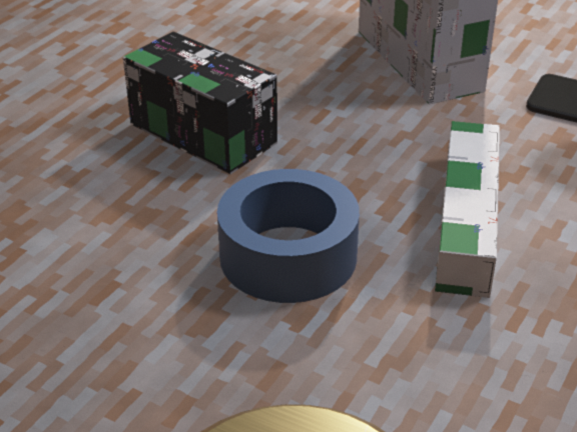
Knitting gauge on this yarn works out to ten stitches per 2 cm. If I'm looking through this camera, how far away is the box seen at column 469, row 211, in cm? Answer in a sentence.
It's roughly 79 cm from the lens.
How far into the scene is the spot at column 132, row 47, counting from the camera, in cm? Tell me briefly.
Depth: 109.2 cm.
